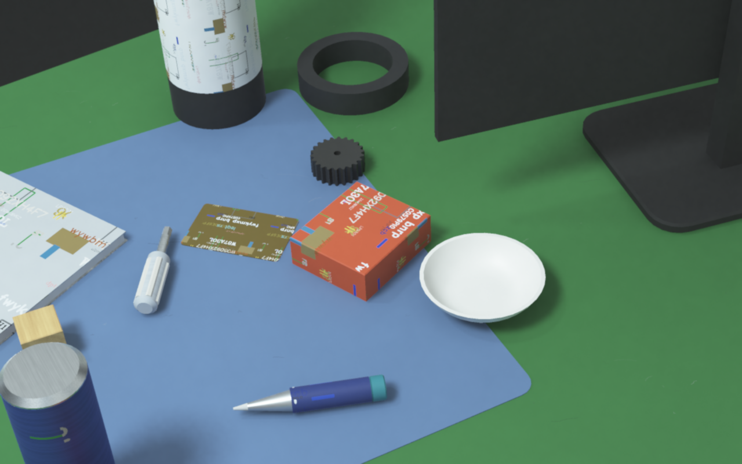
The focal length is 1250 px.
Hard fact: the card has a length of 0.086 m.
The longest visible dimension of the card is 0.086 m.
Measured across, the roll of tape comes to 0.103 m.
